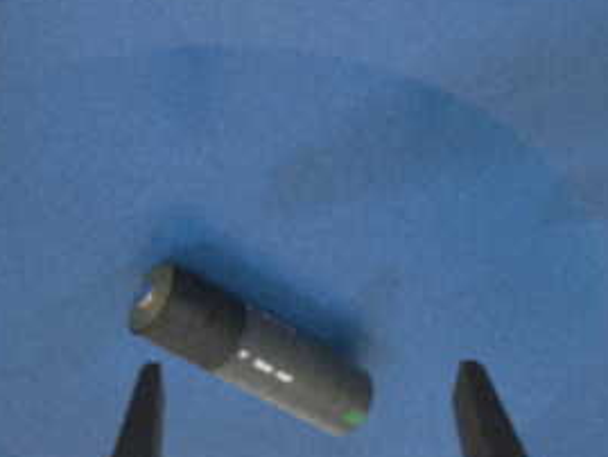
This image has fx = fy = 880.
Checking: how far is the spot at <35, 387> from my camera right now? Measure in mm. 192
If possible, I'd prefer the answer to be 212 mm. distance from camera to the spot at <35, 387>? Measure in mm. 192
